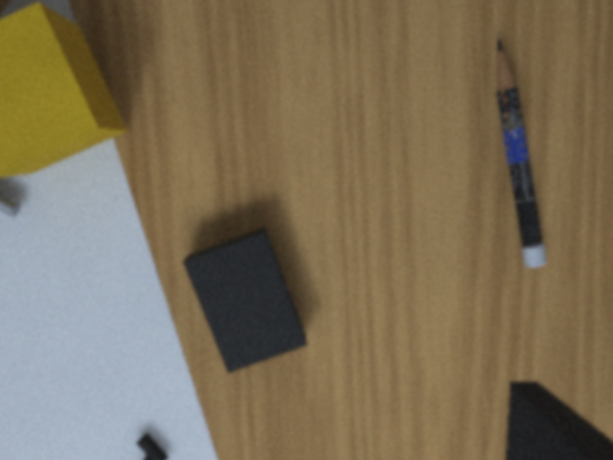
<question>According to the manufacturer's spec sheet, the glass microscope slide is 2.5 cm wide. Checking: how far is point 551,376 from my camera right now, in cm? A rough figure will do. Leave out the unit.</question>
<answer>29</answer>
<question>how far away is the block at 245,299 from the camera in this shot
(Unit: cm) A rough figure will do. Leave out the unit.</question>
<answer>26</answer>
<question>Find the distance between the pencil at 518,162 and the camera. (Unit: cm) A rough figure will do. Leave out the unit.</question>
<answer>27</answer>
